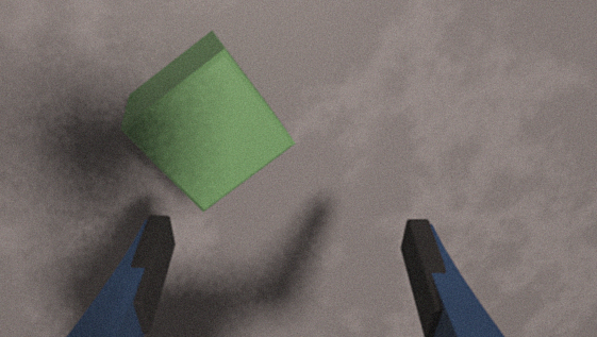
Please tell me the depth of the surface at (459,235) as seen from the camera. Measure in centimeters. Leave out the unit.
24.8

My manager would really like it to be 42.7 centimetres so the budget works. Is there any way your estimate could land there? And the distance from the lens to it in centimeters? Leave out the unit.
24.8

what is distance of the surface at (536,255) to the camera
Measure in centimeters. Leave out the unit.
27.3

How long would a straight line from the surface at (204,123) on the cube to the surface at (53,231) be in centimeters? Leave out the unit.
9.6

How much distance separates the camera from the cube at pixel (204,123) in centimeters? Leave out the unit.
13.9

